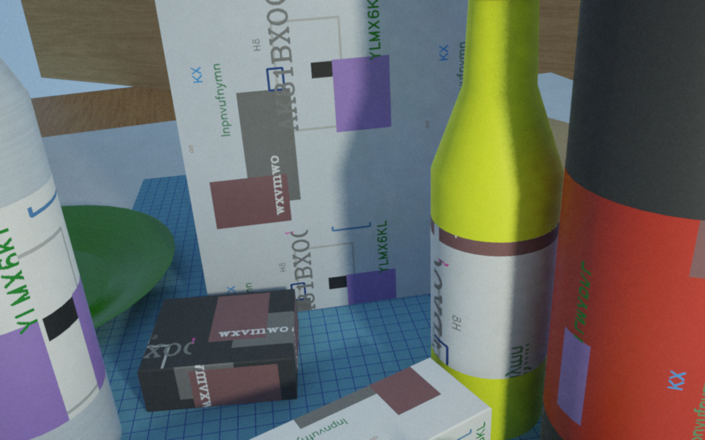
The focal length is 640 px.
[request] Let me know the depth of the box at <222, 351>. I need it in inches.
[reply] 14.2 inches
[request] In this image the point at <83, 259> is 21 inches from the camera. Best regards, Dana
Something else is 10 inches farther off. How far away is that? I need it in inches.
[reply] 31 inches
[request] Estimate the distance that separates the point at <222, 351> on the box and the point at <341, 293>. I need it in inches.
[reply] 4.4 inches
